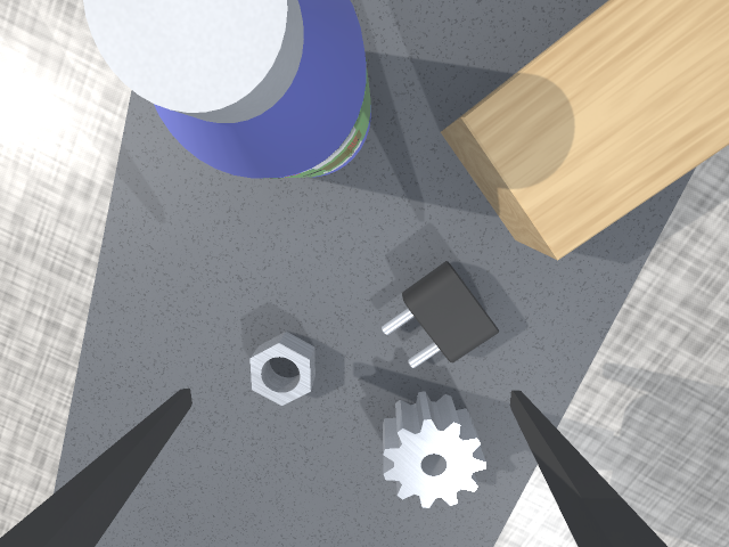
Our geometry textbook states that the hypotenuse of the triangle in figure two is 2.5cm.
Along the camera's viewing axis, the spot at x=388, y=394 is 19cm out.
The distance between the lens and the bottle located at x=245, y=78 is 6.1cm.
